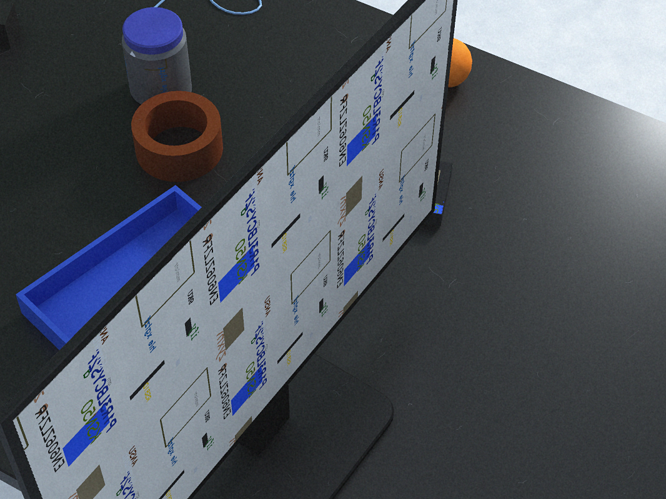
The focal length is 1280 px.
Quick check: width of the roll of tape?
I'd estimate 4.2 inches.
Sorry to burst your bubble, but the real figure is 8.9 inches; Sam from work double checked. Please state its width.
8.9 inches wide.
